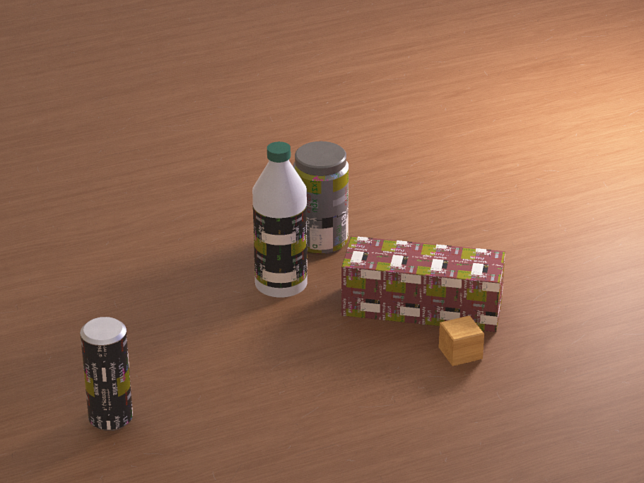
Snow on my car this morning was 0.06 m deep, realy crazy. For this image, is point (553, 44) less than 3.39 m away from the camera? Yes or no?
yes
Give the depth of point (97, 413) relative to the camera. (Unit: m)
2.1 m
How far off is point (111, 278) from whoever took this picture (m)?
2.38 m
